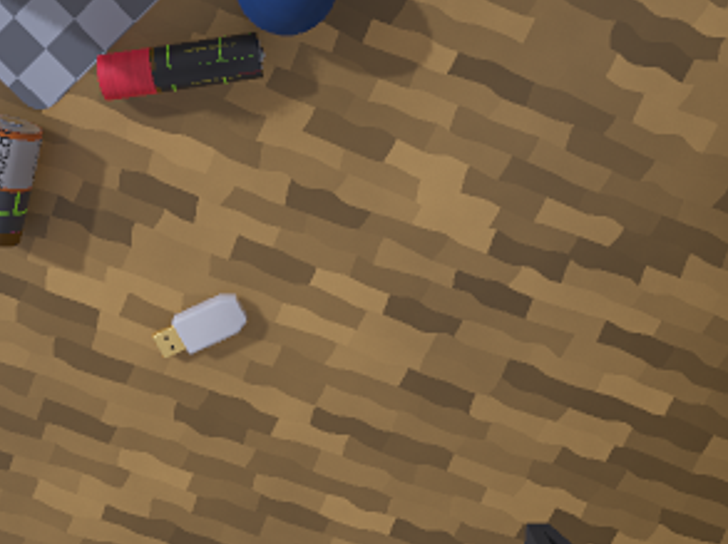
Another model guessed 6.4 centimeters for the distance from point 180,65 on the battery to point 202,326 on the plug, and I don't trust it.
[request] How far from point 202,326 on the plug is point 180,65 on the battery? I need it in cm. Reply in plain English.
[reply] Close to 11.5 centimeters.
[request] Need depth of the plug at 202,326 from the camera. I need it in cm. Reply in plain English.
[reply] 40.9 centimeters or so.
